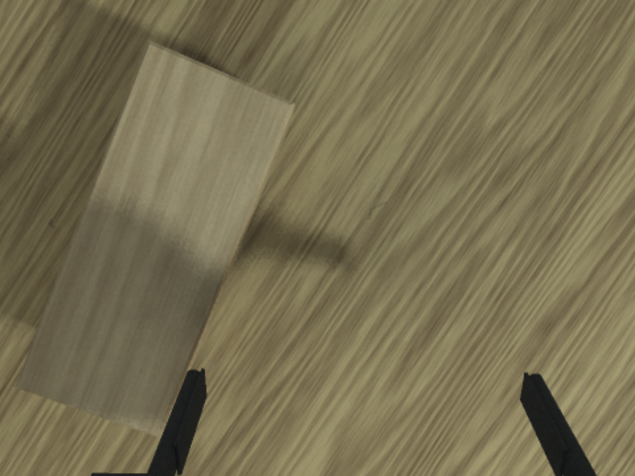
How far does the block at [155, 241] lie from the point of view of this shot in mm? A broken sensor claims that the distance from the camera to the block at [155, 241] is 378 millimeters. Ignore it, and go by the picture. 181
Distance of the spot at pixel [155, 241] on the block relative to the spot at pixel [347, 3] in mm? 121
